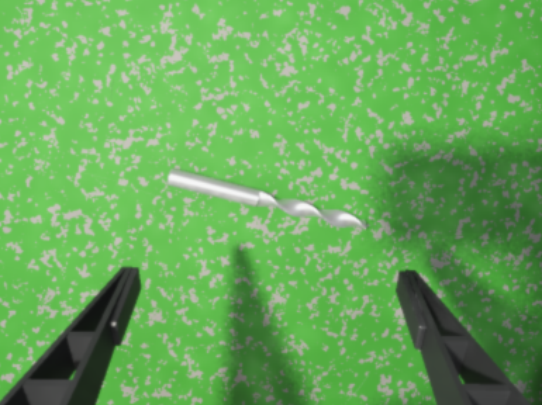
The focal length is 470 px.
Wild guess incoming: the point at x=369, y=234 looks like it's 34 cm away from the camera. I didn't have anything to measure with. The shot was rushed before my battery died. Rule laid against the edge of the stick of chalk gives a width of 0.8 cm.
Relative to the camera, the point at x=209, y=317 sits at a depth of 27 cm.
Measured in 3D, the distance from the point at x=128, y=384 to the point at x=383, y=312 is 15.1 cm.
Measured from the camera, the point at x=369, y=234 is 26.9 cm away.
